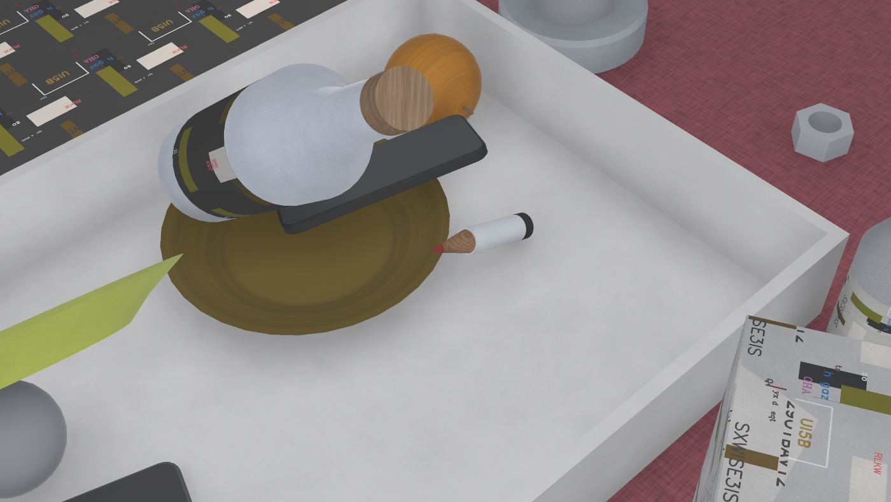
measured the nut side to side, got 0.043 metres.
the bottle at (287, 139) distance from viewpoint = 0.556 metres.
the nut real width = 0.043 metres.
